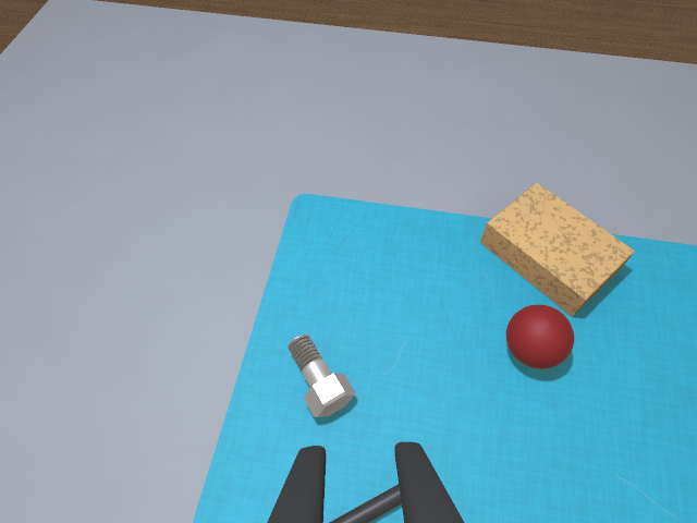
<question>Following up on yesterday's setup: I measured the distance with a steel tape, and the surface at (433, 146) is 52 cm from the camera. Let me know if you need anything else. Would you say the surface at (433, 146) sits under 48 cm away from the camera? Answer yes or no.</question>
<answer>No.</answer>
